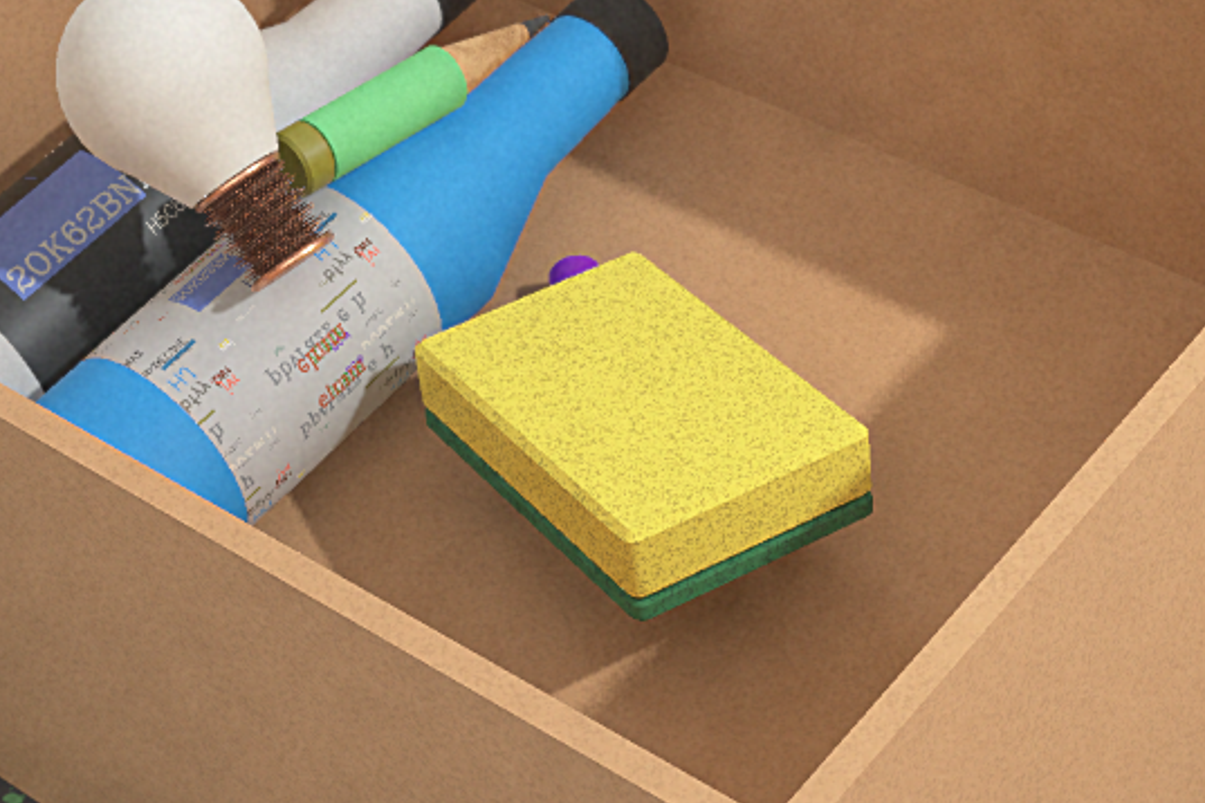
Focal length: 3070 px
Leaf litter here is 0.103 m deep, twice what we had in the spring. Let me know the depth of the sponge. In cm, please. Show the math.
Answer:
Actual size ~ 7.2 cm
Opposite edges: (544, 535), (737, 329)
Size in pixels = sqrt((737 - 544)**2 + (535 - 329)**2) = 282 px
Distance = focal length * actual size / size in pixels = 3070 * 7.2 / 282 = 78.4 cm
